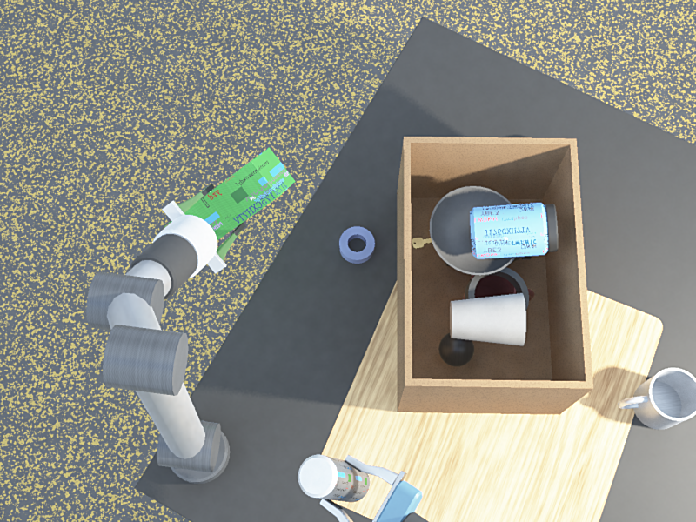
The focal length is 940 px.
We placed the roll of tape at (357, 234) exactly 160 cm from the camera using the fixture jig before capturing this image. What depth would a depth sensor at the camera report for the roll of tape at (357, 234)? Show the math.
Depth = 160.0 cm (from the question)
So the depth is 160.0 cm.
